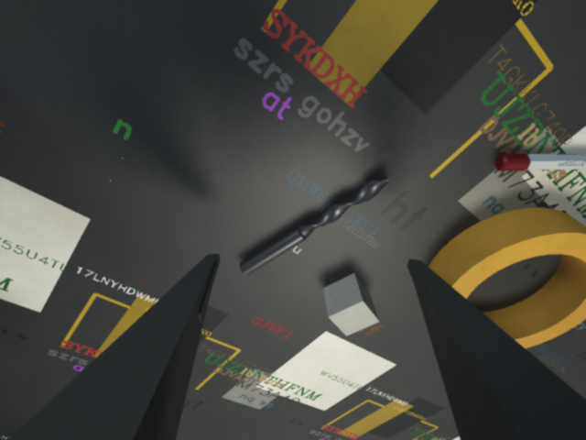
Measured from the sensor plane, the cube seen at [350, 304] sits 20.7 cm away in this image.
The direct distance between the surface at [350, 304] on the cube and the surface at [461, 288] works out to 6.9 cm.
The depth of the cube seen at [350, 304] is 20.7 cm.
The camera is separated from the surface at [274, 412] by 33 cm.
